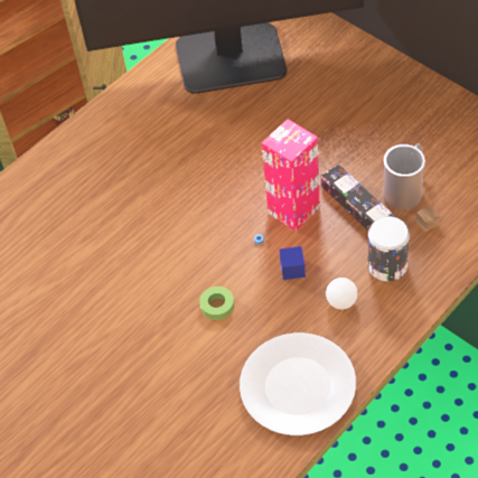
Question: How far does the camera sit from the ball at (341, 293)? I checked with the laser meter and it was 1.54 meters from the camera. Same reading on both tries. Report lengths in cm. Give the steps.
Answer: Depth = 154.0 cm, as given
There's nothing to calculate: the depth is 154.0 cm.
